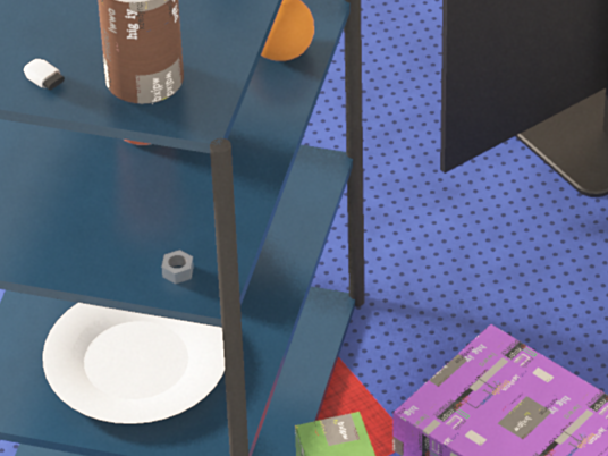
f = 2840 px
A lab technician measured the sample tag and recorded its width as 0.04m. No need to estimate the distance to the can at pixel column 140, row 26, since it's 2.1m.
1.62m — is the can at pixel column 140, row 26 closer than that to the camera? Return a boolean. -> False
